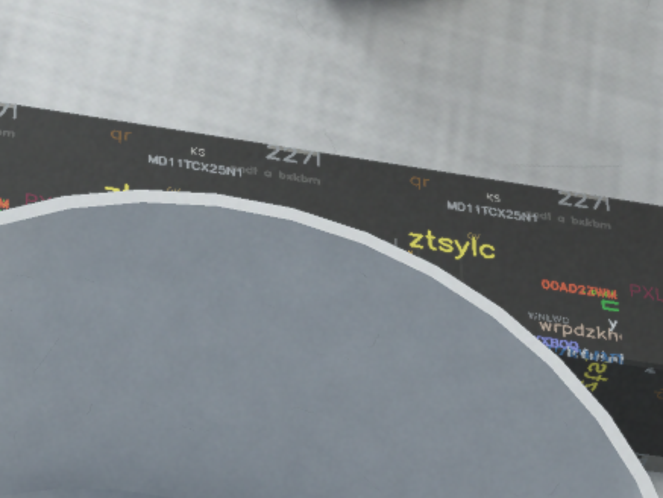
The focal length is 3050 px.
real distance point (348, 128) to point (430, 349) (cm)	15
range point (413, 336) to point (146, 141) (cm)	10
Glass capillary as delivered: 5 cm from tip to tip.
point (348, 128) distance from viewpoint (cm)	73
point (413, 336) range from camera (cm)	59
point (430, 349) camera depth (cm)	59
